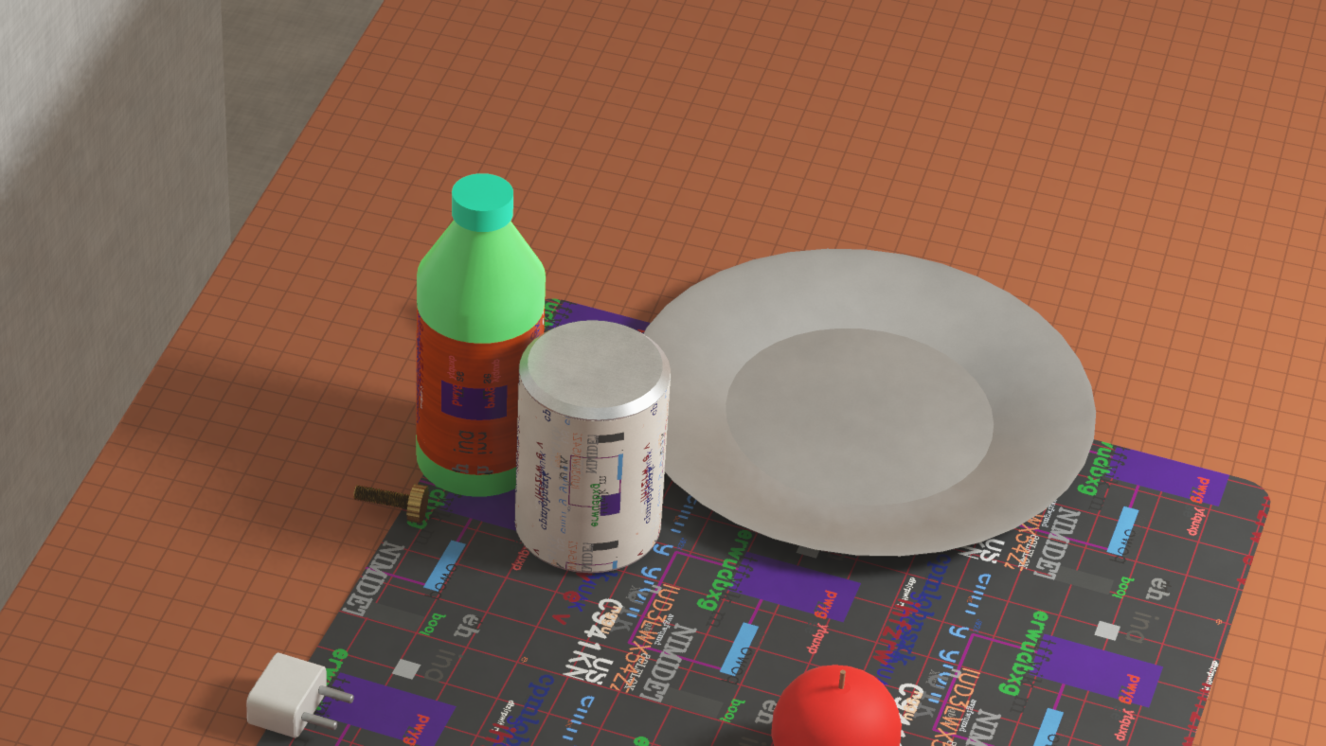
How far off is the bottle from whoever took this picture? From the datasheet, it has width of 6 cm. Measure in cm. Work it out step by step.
True span = 6.0 cm (given)
Endpoints: (416, 334), (539, 335)
Span in the image = √((539 − 416)² + (335 − 334)²) = 123 px
Focal length ≈ 3490 px
Distance from the camera = focal length × true span ÷ span in the image = 3490 × 6.0 ÷ 123 = 170.2 cm
